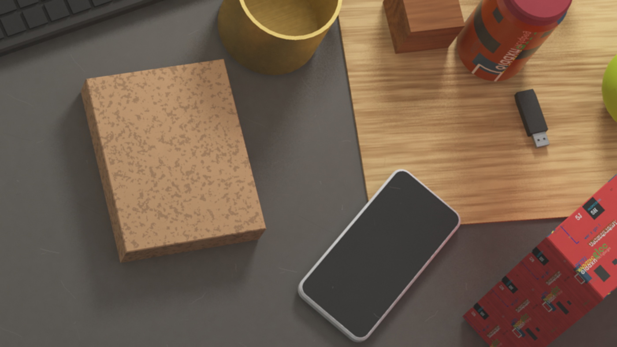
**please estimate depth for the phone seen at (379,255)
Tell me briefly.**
1.95 metres from the camera.

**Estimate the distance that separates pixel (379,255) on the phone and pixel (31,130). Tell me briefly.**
Looks like 0.29 metres.

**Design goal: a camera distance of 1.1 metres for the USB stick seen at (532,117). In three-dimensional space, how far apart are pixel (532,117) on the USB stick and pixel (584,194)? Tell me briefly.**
Just about 0.08 metres.

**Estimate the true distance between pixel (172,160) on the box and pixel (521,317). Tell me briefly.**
0.3 metres or so.

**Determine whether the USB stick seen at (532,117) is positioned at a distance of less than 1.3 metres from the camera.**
no

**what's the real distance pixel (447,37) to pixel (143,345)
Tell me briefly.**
Roughly 0.37 metres.

